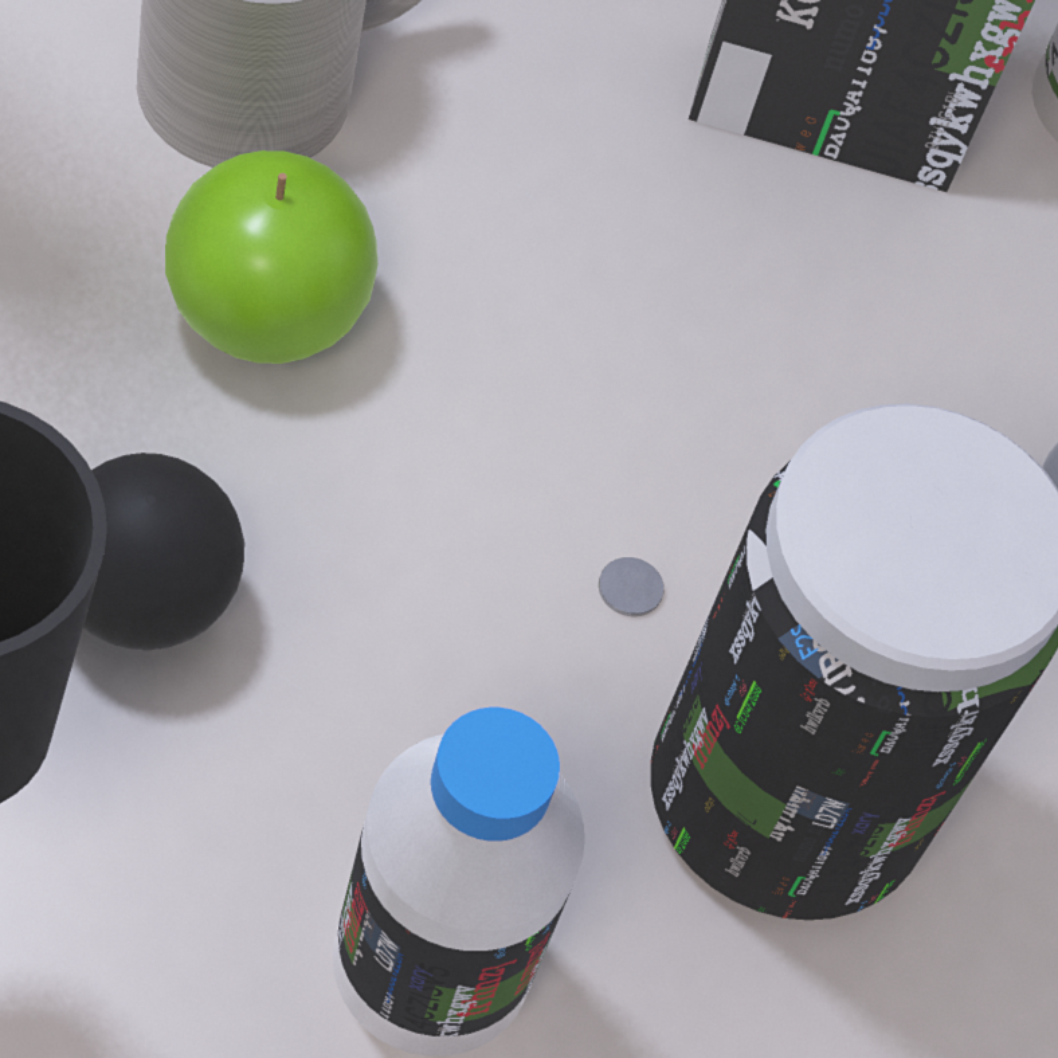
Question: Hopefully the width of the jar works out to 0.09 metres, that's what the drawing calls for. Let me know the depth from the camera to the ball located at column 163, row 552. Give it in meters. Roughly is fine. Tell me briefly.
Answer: I'd say 0.79 metres.

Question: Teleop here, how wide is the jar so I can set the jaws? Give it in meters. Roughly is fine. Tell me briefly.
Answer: 0.08 metres

